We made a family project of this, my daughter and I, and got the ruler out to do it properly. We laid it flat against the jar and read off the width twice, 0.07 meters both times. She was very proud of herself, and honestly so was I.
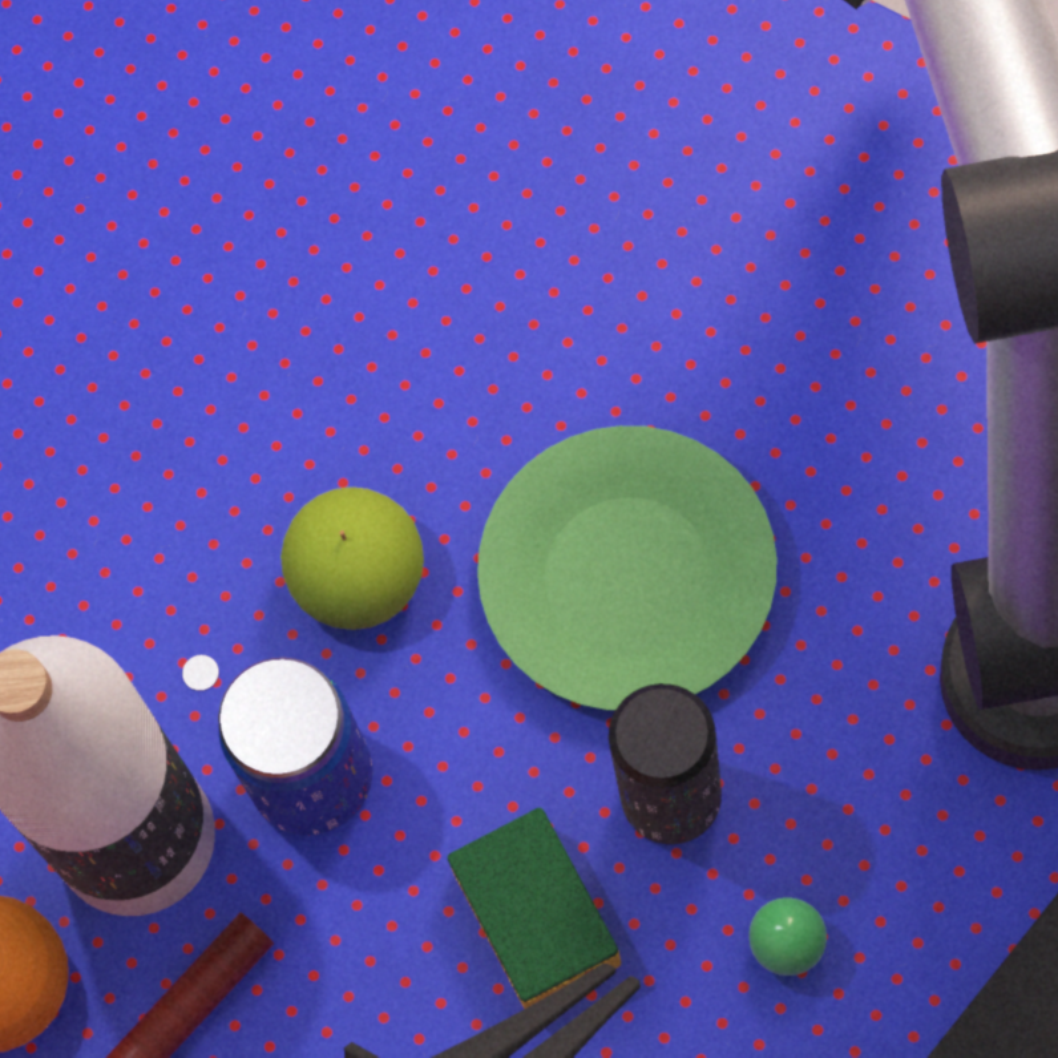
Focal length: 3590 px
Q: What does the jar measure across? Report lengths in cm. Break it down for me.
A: Actual size = 7.0 cm (your figure)
No estimate is needed, so the answer is 7.0 cm.
